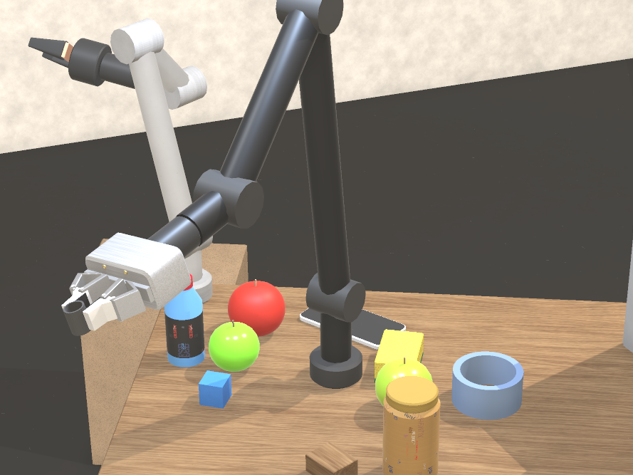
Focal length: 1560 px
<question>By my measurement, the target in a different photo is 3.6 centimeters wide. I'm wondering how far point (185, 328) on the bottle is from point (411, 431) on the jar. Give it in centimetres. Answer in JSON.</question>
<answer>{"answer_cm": 42}</answer>
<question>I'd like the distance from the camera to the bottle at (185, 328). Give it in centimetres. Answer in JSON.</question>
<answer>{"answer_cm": 219}</answer>
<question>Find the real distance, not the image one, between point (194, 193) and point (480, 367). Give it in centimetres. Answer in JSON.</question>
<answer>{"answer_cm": 56}</answer>
